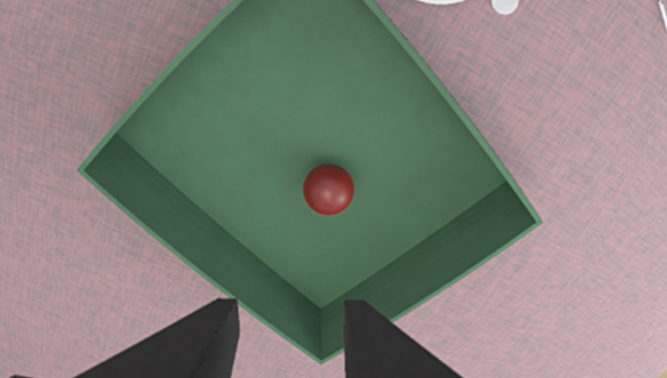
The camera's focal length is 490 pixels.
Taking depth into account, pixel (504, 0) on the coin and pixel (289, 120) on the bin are 19.7 centimeters apart.
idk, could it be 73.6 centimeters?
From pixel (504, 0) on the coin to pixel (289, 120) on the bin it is 19.7 centimeters.
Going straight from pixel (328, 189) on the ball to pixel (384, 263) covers 12.6 centimeters.
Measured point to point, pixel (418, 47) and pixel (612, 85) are 18.5 centimeters apart.
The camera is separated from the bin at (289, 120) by 39.5 centimeters.
